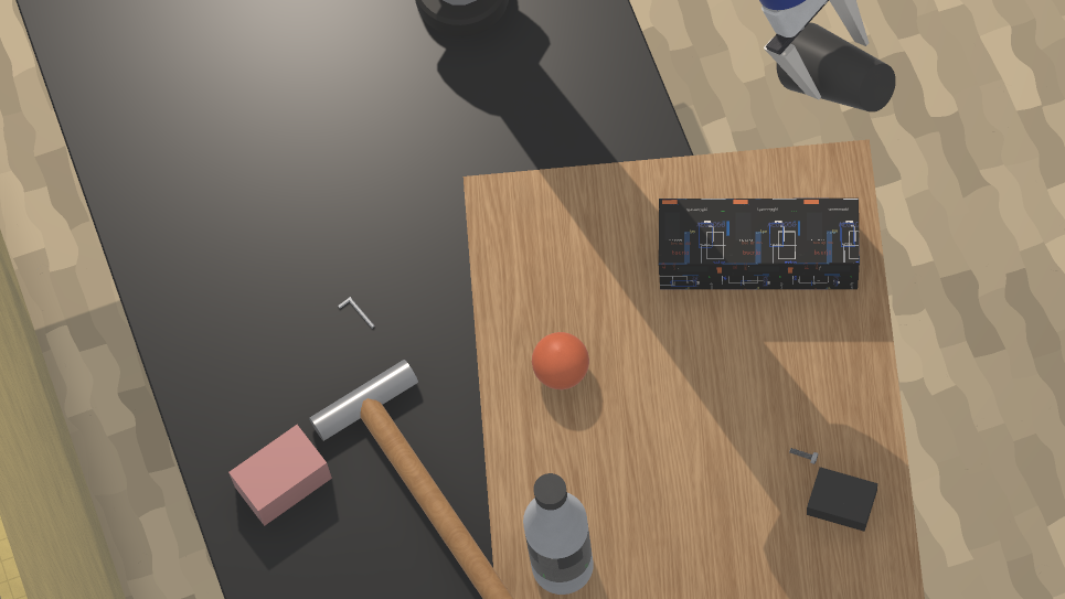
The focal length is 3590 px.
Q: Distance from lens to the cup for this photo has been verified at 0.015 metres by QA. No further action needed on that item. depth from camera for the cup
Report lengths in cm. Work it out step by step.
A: 0.015 metres can't be right, so I'll go by the picture.
Actual size ≈ 10.3 cm
Endpoints: (795, 48), (888, 101)
Size in the image = √((888 - 795)² + (101 - 48)²) = 107 px
Distance from the camera = focal length · actual size / size in the image = 3590 · 10.3 / 107 = 345.6 cm
